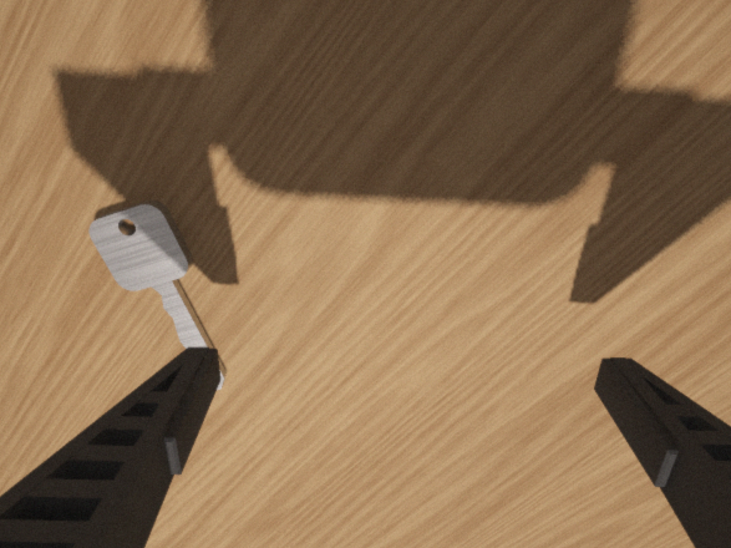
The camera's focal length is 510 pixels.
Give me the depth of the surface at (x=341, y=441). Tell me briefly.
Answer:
14 cm from the camera.
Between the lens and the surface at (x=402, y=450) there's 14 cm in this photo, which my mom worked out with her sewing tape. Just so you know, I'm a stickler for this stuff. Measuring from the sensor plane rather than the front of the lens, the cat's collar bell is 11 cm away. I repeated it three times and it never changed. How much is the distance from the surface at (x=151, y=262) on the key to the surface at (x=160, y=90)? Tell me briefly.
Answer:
Straight line: 4 cm.
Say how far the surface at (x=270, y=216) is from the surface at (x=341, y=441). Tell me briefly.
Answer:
I get 7 cm.
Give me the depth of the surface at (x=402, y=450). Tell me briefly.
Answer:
14 cm, going by the figure you gave.
